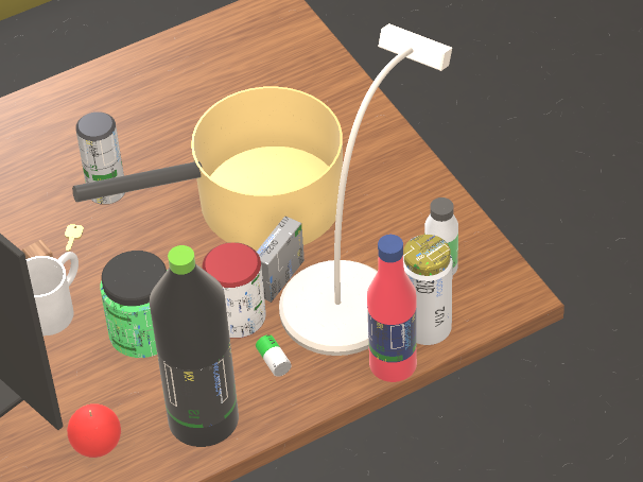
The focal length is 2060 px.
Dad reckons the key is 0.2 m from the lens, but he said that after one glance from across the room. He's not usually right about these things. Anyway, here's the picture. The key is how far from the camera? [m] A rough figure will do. 2.8 m
